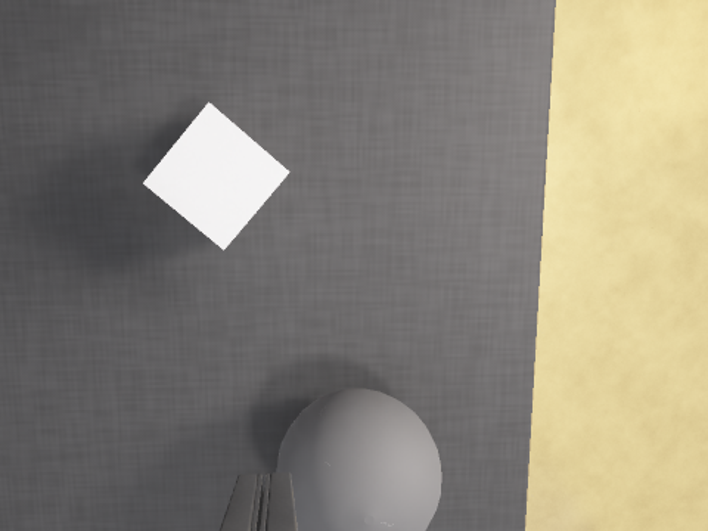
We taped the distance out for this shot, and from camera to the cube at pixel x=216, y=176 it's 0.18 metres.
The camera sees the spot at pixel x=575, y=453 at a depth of 0.98 metres.
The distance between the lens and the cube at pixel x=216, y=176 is 0.18 metres.
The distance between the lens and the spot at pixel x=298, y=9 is 0.21 metres.
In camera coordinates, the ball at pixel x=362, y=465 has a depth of 0.18 metres.
